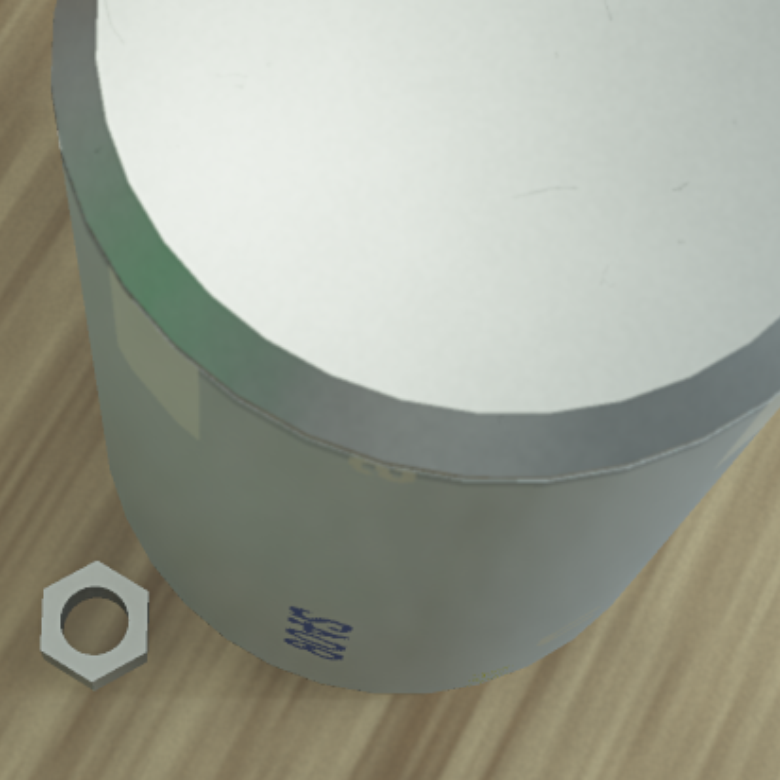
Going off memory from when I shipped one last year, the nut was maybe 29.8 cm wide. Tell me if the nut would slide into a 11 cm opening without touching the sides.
Yes.
